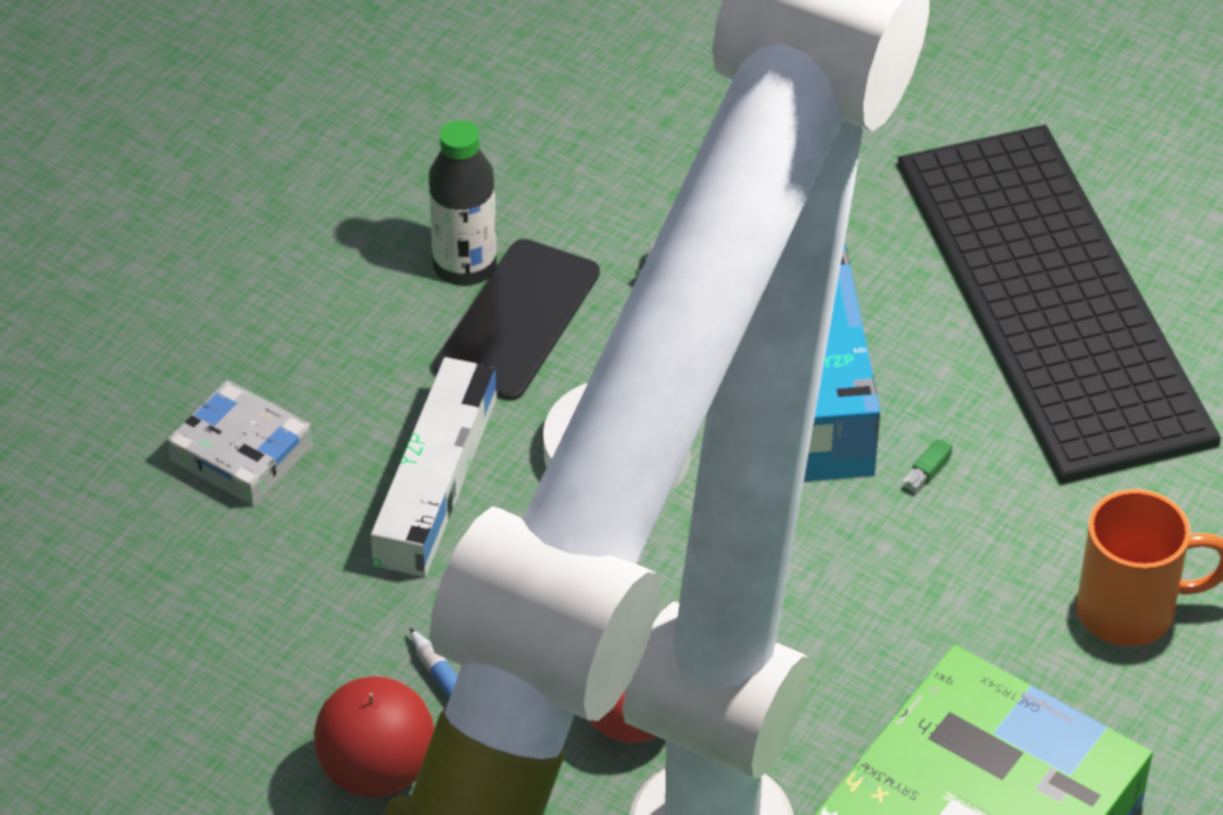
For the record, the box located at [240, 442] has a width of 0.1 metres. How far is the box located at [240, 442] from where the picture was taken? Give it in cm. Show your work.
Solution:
True size = 10.0 cm (given)
Edges: (192, 416), (288, 468)
Apparent size = sqrt((288 - 192)^2 + (468 - 416)^2) = 109 px
Focal length ≈ 3500 px
Distance from the camera = focal length * true size / apparent size = 3500 * 10.0 / 109 = 321.1 cm
